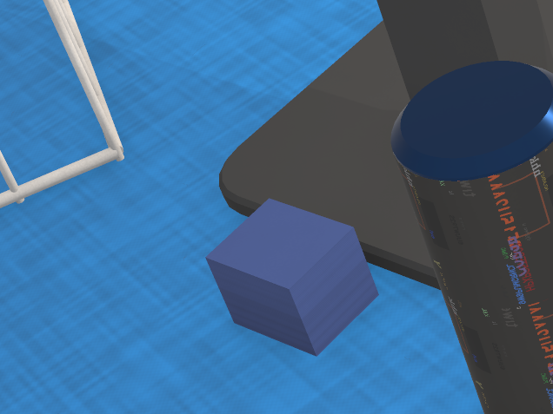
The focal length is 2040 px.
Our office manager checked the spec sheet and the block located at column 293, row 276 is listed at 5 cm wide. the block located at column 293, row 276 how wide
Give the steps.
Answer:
Physical size ≈ 5.0 cm (your figure)
So the width is 5.0 cm.
